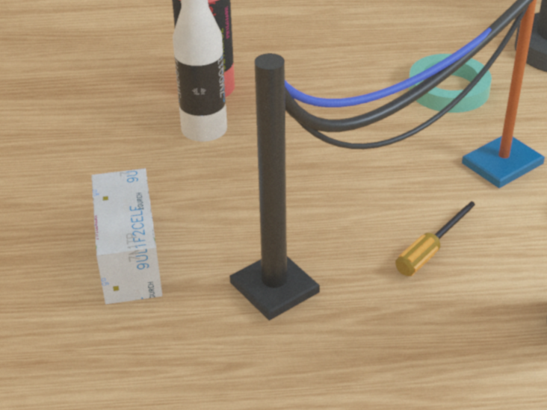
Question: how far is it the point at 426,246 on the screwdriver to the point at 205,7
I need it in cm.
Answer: That's roughly 38.7 cm.

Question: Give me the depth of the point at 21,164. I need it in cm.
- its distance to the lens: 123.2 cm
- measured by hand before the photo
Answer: From what you told me, 123.2 cm.

